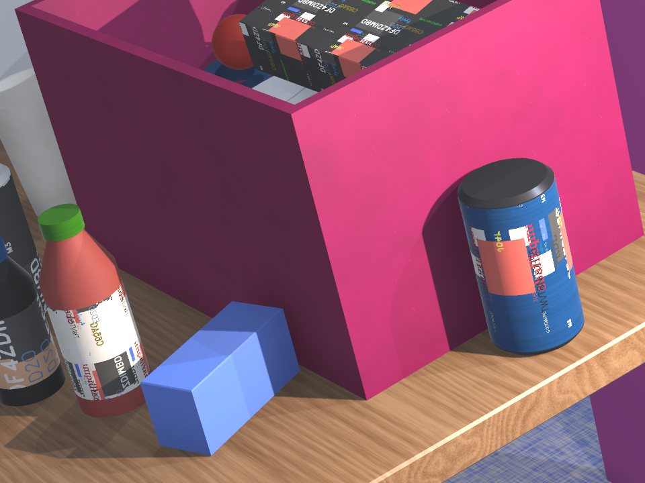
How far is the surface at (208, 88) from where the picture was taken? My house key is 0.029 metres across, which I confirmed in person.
1.51 metres.
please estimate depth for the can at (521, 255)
1.49 metres.
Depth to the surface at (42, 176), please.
1.87 metres.
